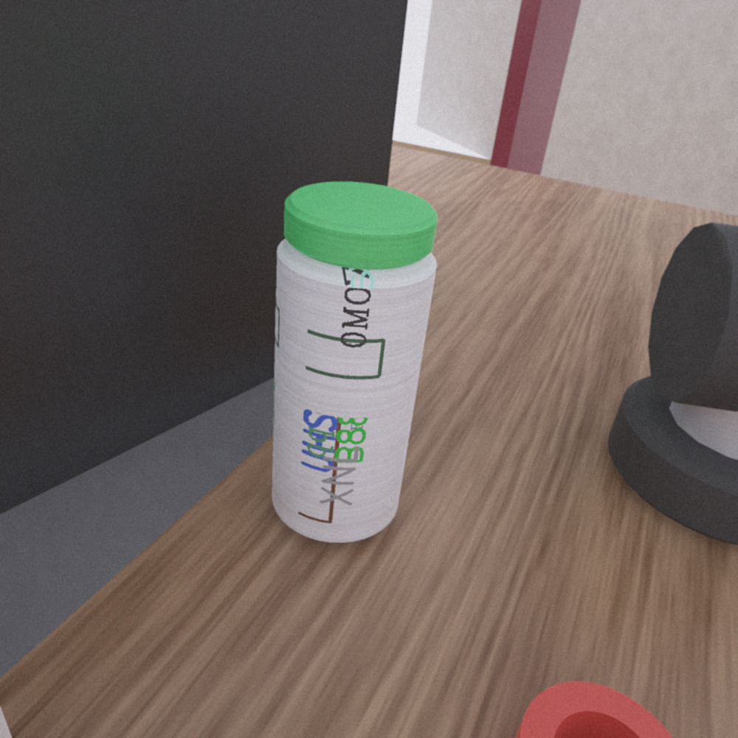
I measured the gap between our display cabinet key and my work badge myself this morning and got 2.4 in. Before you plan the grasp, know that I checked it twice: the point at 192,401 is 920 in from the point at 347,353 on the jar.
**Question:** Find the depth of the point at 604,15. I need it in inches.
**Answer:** About 137.1 in.

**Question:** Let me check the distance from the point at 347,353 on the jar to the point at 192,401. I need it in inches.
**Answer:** Roughly 5.9 in. The 920 in figure must have the wrong number or unit.

